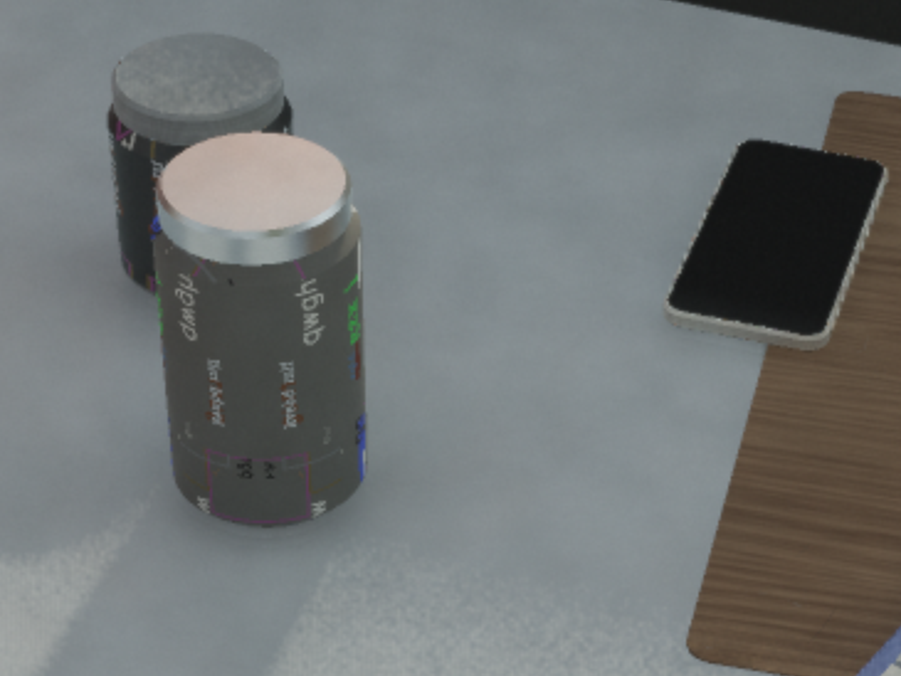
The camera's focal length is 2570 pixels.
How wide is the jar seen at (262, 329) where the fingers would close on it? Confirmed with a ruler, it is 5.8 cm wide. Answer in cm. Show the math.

Actual size = 5.8 cm (from the question)
There's nothing to calculate: the width is 5.8 cm.
